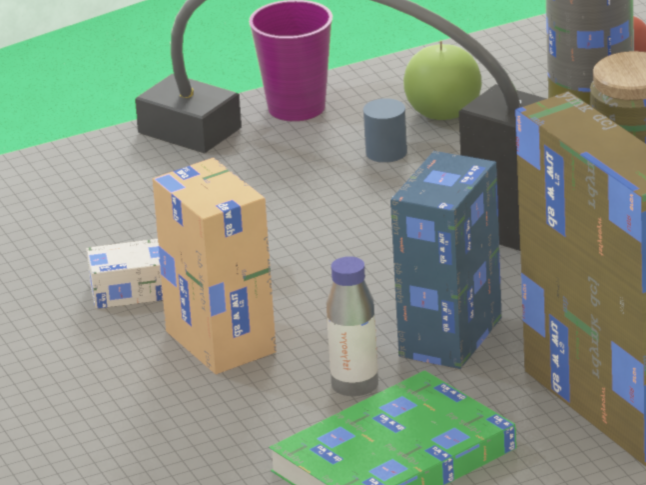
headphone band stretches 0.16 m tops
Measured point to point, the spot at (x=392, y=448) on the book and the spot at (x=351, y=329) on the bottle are 0.14 m apart.
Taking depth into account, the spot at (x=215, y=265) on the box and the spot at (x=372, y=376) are 0.17 m apart.
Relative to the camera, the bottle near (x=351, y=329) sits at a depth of 3.42 m.
